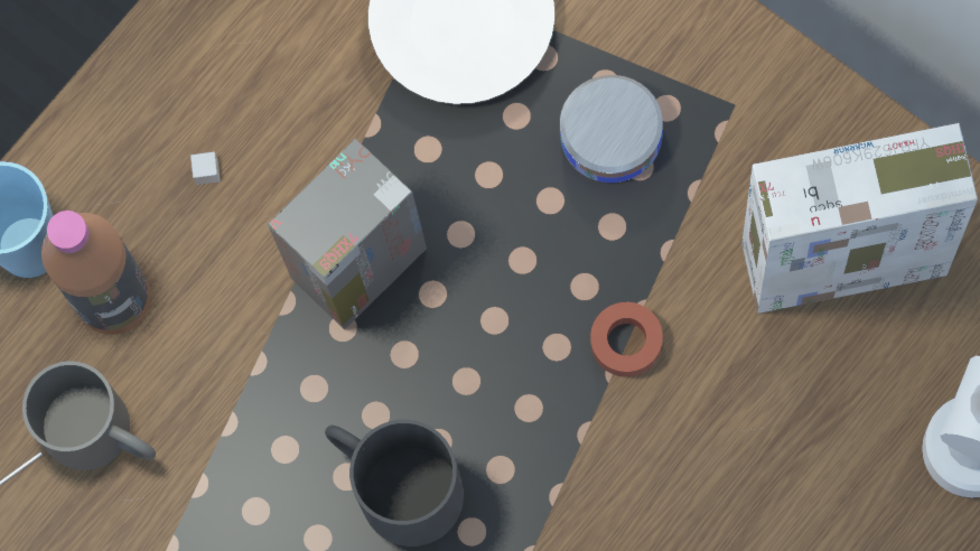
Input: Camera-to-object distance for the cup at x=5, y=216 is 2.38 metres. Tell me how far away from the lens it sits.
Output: It's 2.38 metres.
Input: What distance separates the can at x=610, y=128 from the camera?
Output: Depth: 2.35 metres.
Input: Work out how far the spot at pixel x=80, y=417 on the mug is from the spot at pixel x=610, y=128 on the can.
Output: I get 0.5 metres.
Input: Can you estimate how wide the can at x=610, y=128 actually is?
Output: 0.08 metres wide.
